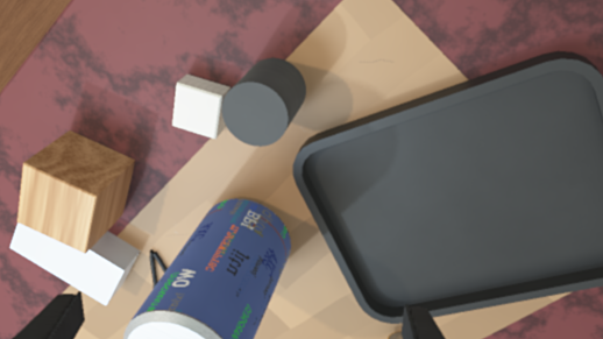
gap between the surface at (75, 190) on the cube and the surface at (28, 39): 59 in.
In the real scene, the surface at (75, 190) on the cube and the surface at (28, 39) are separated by 59 in, point to point.
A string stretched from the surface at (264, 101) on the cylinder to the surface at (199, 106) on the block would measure 2.9 in.
